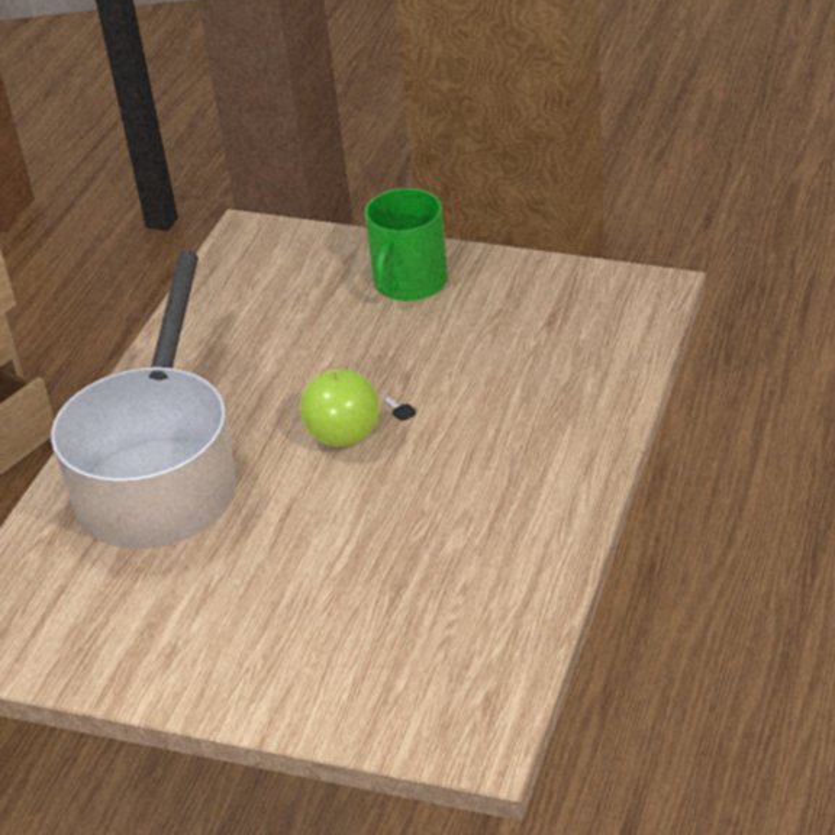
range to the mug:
2.04m
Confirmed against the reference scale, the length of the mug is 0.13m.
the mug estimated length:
0.13m
